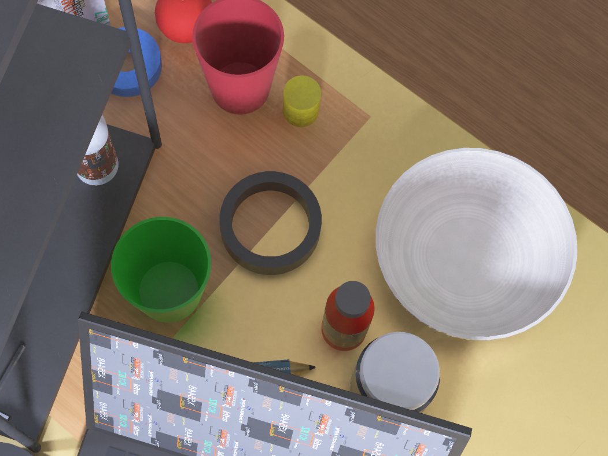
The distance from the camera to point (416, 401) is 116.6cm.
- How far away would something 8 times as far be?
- 932.8cm
